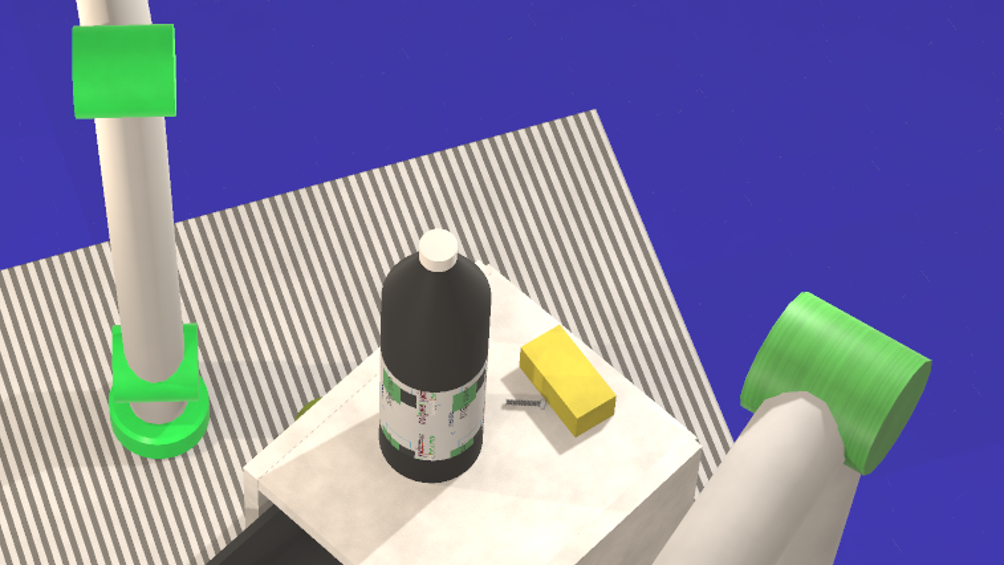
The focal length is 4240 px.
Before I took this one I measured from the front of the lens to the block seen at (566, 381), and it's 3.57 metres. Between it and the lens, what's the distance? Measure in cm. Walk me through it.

Distance ≈ 357.0 cm (given)
So the depth is 357.0 cm.
